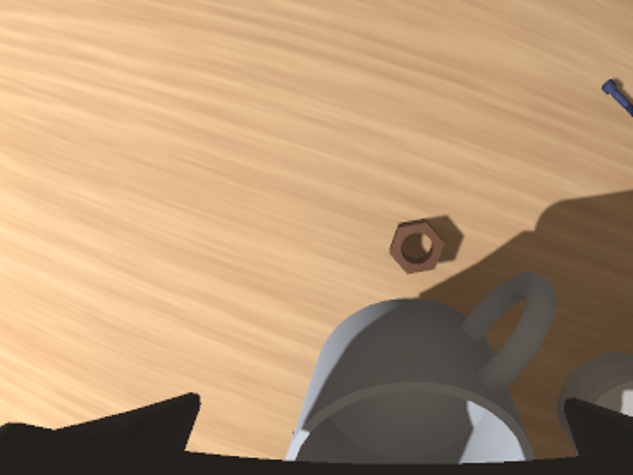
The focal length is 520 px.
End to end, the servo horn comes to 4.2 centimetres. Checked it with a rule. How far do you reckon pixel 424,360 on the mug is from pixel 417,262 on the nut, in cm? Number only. 5.7
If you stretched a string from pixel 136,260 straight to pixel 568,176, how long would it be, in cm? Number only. 19.4
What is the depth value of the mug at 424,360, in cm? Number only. 15.7
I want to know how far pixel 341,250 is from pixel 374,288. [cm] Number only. 2.1
